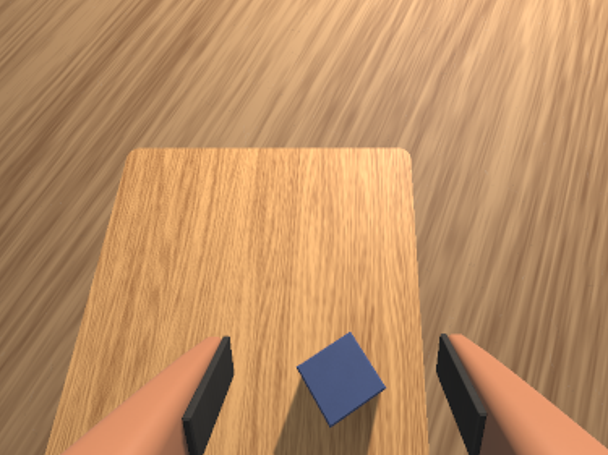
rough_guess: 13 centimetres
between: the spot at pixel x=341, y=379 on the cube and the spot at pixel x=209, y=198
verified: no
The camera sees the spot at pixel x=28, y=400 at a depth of 24.4 centimetres.
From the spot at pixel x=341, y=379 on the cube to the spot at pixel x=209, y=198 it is 17.4 centimetres.
